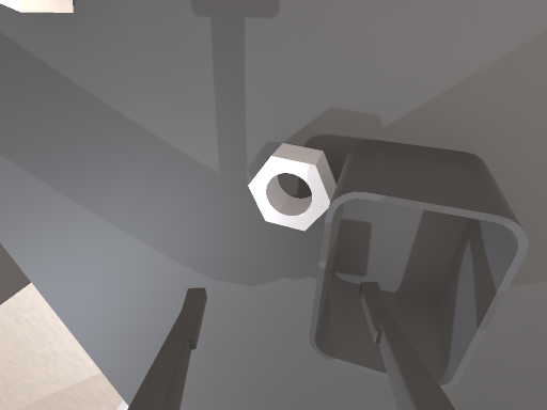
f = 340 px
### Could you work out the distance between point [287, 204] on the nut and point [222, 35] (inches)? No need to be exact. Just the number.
4

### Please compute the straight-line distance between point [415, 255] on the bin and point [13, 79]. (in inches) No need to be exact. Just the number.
11

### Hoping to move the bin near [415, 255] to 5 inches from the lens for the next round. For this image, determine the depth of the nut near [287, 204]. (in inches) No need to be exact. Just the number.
7

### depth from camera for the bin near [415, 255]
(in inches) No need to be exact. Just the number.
7

